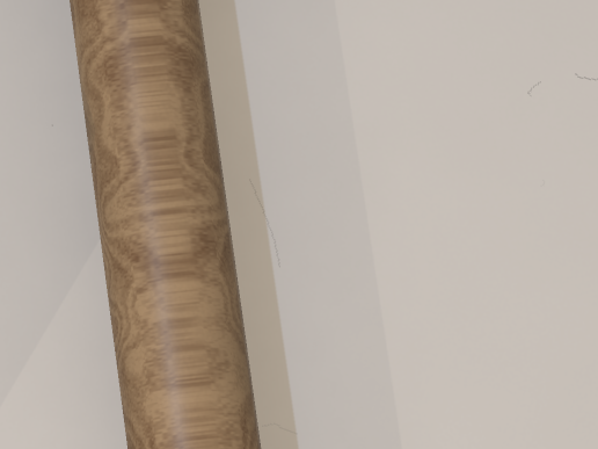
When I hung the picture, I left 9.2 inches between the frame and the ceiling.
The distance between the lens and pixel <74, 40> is 27.6 inches.
